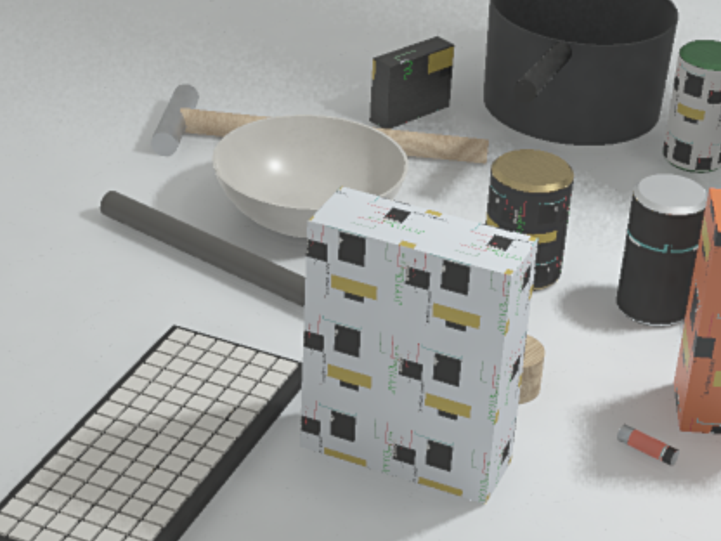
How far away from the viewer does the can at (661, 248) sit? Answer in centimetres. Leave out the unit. 148
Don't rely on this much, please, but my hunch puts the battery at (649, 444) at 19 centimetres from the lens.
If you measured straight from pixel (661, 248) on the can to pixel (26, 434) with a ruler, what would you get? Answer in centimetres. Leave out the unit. 55
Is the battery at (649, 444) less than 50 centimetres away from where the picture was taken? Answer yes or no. No
